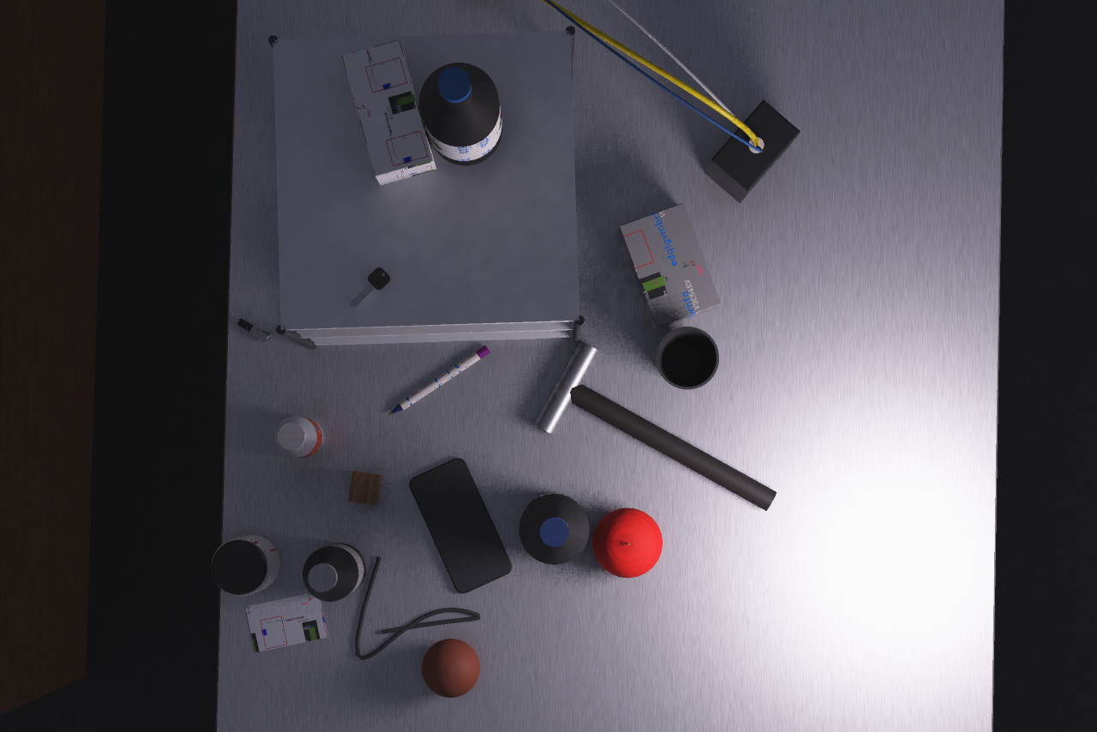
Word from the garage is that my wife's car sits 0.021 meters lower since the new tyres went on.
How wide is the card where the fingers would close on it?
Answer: Approximately 0.05 meters.
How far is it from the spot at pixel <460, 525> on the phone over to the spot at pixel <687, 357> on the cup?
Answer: About 0.33 meters.
